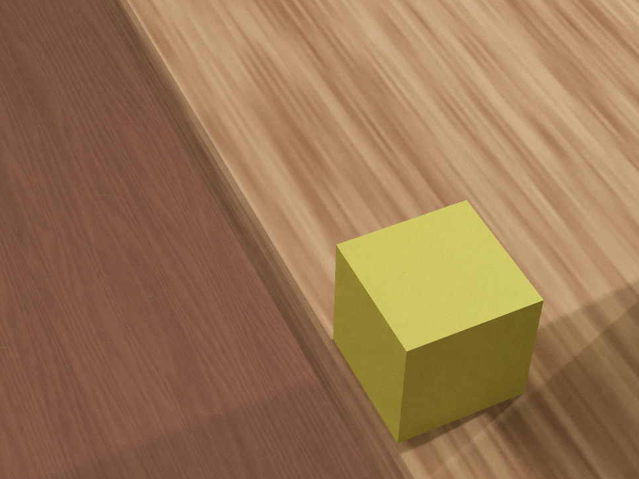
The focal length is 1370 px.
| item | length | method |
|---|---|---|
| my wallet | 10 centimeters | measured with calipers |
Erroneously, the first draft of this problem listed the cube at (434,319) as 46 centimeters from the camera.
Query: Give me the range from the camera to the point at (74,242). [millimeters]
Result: 1696
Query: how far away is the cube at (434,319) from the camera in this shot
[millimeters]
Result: 416
